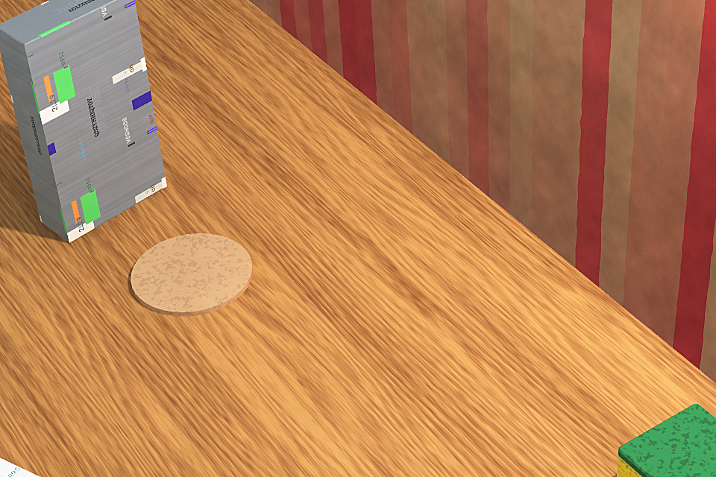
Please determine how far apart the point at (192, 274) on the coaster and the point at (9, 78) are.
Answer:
Around 191 millimeters.
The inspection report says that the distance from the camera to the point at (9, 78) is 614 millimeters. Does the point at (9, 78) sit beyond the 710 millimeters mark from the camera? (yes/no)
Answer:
no
